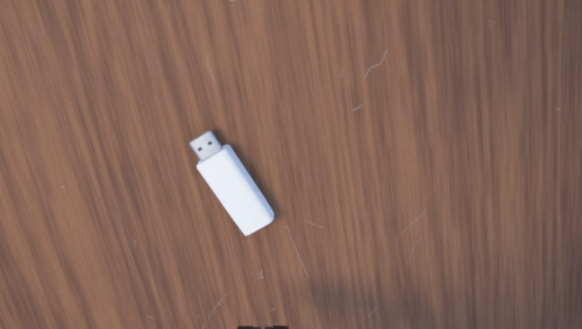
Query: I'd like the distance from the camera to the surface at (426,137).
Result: 15.1 centimeters.
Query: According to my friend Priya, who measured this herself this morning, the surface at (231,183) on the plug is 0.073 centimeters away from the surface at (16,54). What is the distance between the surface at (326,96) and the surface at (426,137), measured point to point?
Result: 3.4 centimeters.
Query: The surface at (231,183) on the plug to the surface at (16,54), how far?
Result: I think there's been a mix-up: it looks like 7.4 centimeters, not 0.073 centimeters.
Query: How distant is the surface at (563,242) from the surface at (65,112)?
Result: 16.8 centimeters.
